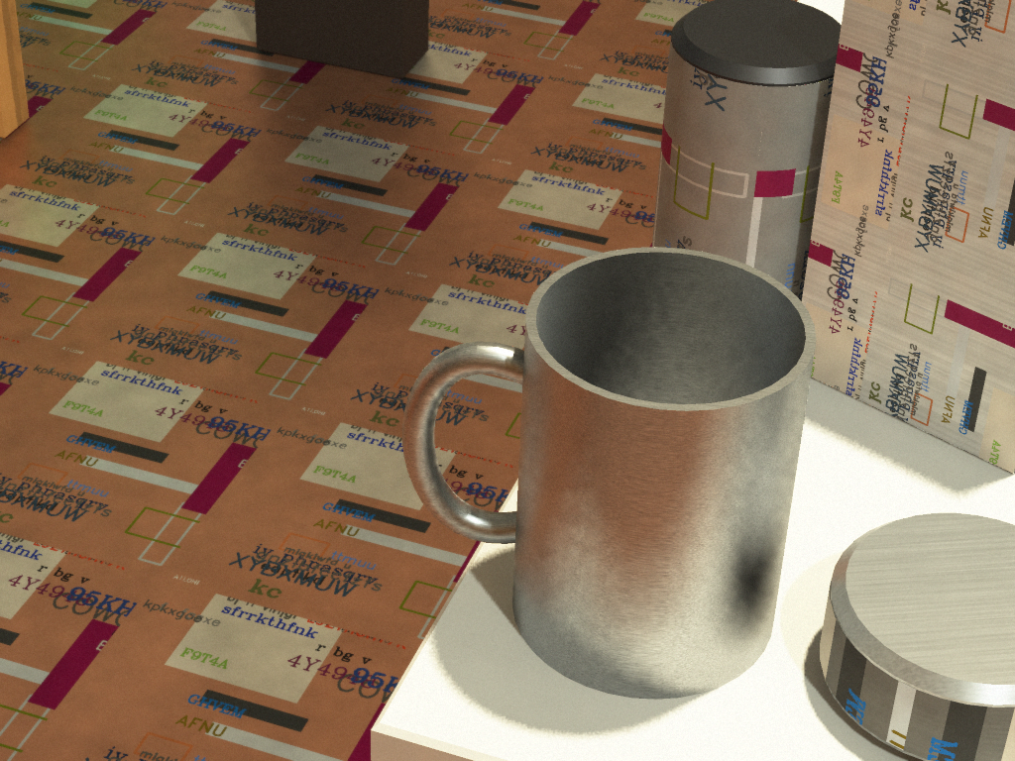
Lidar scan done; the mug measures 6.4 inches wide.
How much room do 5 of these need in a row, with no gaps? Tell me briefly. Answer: Going by the figure you gave, it's 32 inches.
